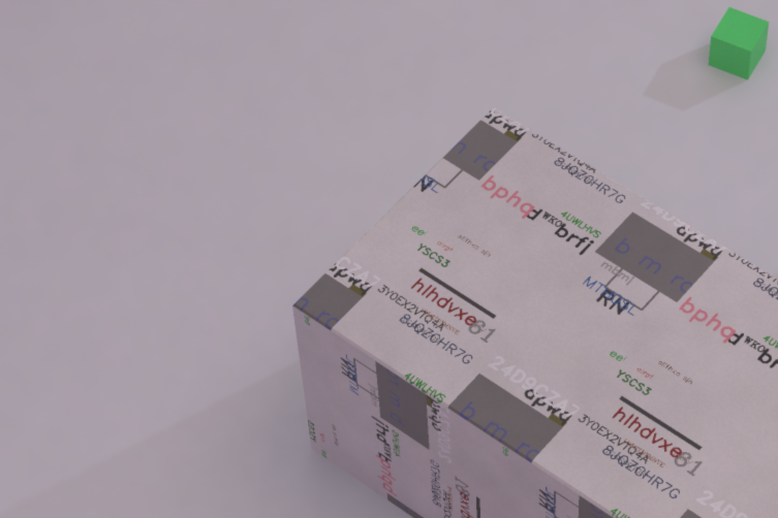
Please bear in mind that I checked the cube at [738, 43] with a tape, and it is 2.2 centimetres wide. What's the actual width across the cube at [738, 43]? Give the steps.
Physical size ≈ 2.2 cm (from the question)
Answer: 2.2 cm
